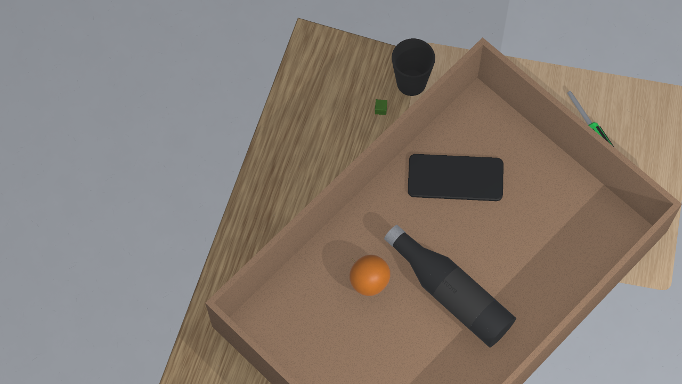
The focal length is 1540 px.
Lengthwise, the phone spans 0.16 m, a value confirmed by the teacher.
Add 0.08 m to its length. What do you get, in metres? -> 0.24 m.
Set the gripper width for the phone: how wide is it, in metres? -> 0.08 m.
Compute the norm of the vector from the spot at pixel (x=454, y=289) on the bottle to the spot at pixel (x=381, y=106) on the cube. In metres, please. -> 0.36 m.
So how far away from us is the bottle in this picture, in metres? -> 2.48 m.
